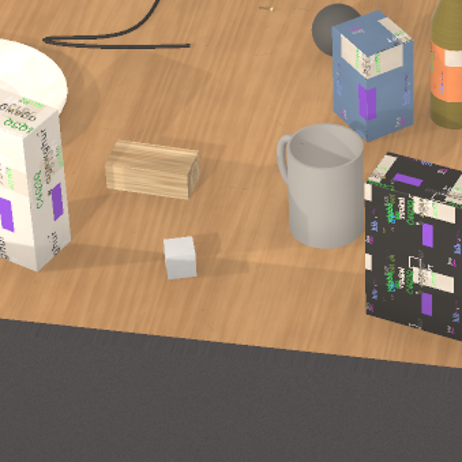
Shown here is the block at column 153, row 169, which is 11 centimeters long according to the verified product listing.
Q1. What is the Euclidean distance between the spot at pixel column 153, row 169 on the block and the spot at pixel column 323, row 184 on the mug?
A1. 24 centimeters

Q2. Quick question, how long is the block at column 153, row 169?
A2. 11 centimeters

